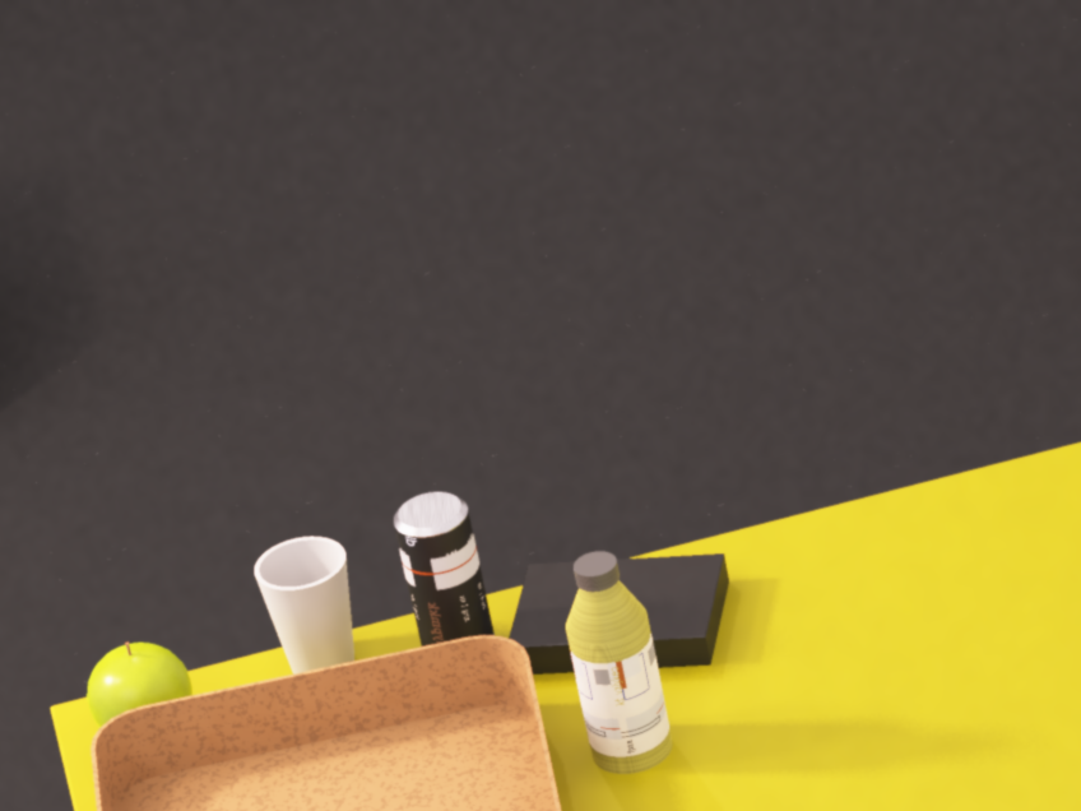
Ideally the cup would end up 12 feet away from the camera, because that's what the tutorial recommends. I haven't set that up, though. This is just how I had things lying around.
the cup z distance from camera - 14 feet.
